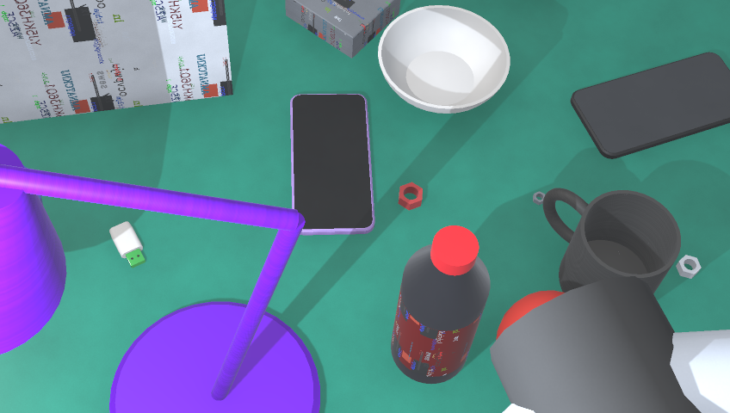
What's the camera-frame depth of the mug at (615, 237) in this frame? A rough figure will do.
About 85 centimeters.

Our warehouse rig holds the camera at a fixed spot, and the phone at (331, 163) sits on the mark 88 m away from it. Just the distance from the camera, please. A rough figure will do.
88 m can't be right. It looks like about 88 centimeters.

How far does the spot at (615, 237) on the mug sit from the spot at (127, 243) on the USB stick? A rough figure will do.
About 40 centimeters.

